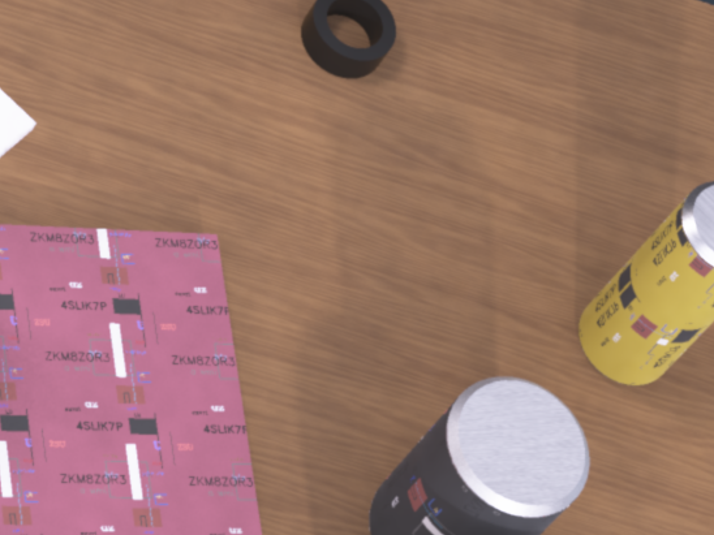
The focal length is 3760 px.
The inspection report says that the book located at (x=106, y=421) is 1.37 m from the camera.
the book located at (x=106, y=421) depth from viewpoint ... 1.37 m
